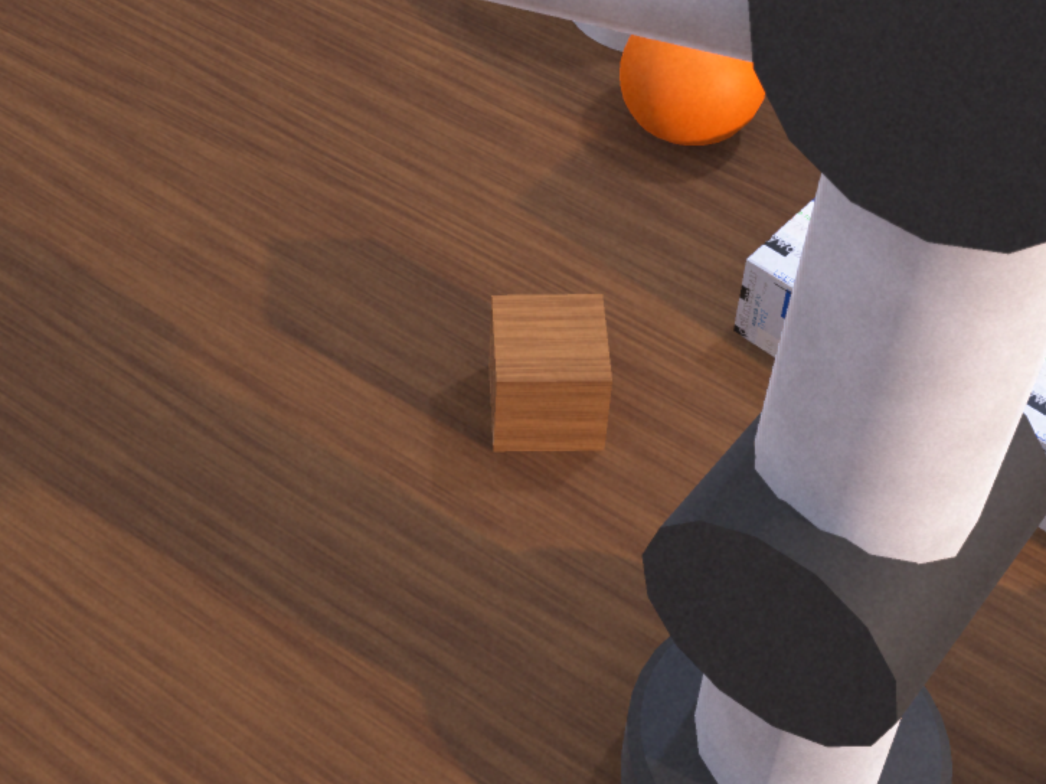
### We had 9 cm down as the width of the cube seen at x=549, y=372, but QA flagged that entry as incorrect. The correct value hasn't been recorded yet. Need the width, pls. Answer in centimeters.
4.5

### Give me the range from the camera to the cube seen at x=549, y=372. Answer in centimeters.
70.2

